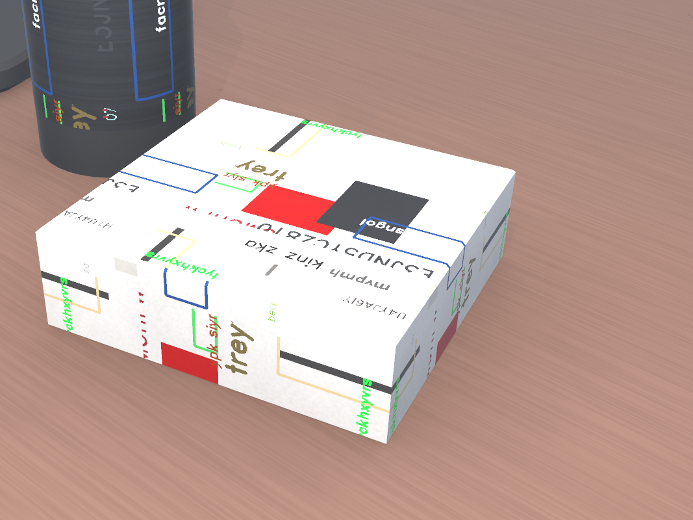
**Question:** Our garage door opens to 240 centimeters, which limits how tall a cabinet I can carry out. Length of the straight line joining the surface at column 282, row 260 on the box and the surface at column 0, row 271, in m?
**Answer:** 0.082

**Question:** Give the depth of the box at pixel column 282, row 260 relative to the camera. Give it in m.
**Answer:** 0.212

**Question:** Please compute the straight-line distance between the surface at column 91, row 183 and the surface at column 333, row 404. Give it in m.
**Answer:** 0.119

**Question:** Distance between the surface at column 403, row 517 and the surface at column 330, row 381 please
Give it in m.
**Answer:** 0.03

